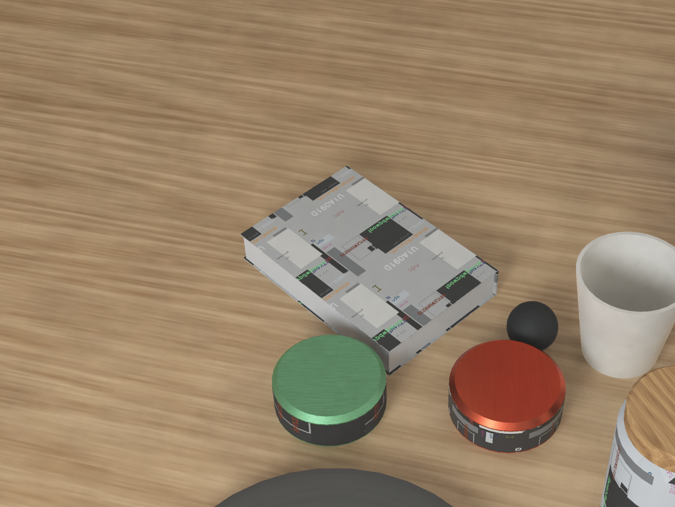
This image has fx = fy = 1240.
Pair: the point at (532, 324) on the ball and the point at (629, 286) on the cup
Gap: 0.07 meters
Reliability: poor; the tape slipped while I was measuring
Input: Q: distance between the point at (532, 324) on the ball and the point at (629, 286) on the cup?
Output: They're about 0.09 meters apart.
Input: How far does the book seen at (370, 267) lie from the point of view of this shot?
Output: That's 1 meter.
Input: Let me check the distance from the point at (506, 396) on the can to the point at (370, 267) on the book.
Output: About 0.17 meters apart.
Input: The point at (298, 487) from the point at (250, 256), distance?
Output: I'd say 0.24 meters.
